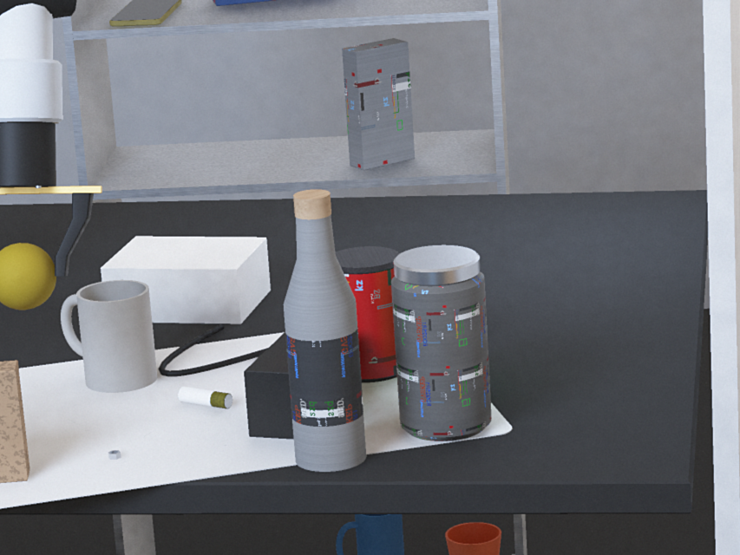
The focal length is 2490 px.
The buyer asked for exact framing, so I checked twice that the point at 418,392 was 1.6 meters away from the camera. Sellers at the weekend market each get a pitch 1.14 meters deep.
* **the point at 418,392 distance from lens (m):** 1.6
